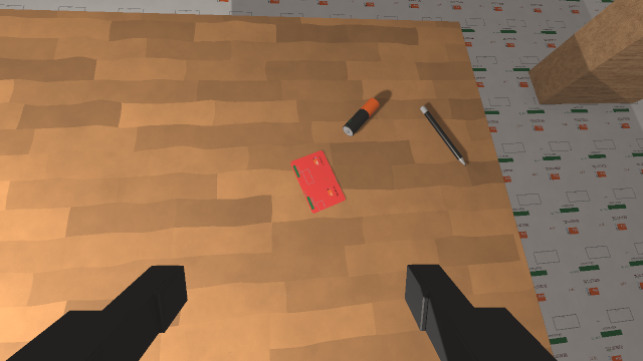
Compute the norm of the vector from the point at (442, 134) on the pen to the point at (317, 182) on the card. Approximately 22 centimeters
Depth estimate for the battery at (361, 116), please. Approximately 44 centimeters
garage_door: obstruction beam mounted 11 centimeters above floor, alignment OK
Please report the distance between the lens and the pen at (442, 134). Approximately 46 centimeters
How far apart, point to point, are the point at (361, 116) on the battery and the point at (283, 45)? Approximately 19 centimeters
